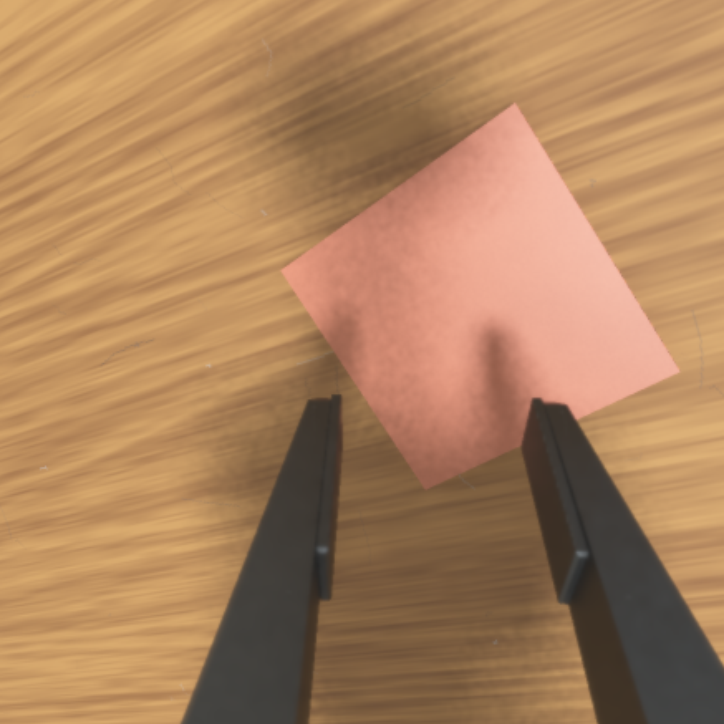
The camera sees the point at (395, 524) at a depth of 18 cm.
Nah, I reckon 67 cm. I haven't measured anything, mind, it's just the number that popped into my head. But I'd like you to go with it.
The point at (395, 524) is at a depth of 18 cm.
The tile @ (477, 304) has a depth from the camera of 14 cm.
